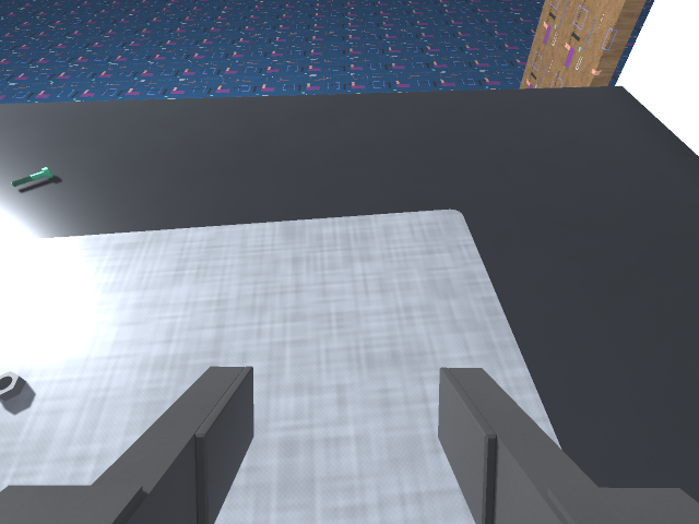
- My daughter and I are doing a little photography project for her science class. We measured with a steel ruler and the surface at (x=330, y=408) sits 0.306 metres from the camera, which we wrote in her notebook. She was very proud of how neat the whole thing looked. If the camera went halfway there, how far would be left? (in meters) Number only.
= 0.153
